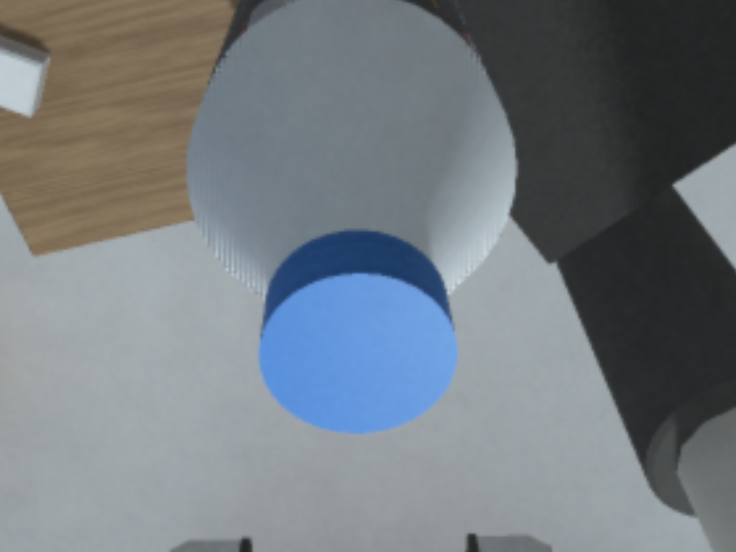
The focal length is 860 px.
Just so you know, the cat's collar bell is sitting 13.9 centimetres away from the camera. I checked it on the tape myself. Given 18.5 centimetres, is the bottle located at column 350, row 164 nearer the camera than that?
yes
